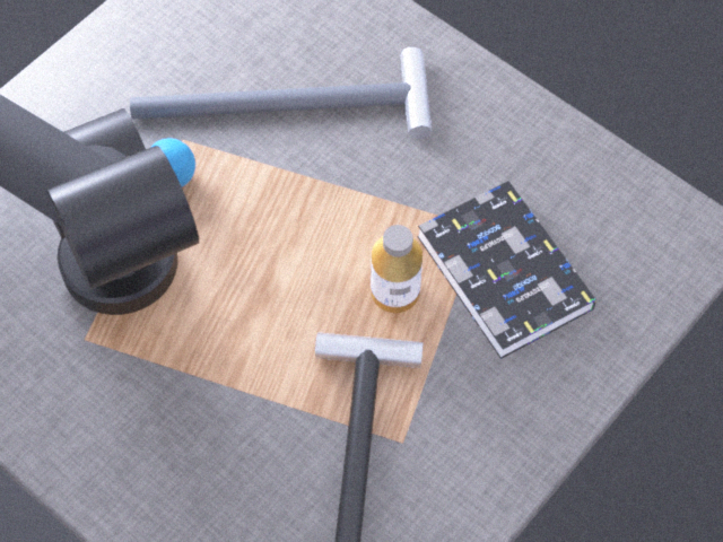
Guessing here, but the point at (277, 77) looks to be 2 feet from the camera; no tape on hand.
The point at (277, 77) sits 5 feet from the camera.
